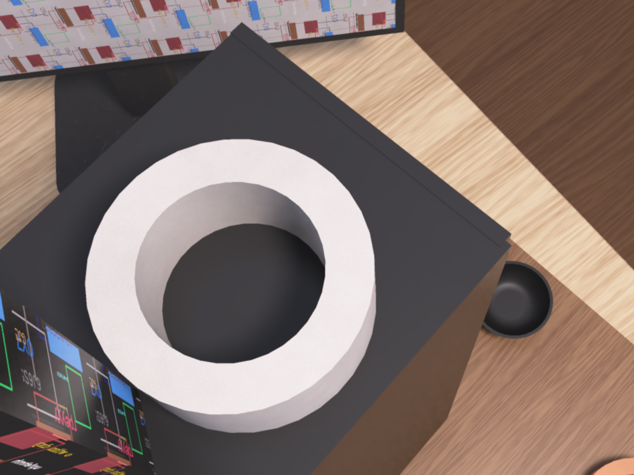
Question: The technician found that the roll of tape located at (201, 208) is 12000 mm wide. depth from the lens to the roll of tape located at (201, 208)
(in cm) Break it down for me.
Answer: 12000 mm can't be right, so I'll go by the picture.
True size ≈ 12.1 cm
Edges: (119, 194), (354, 370)
Size in the image = √((354 − 119)² + (370 − 194)²) = 294 px
Focal length ≈ 930 px
Distance = focal length × true size / size in the image = 930 × 12.1 / 294 = 38.3 cm
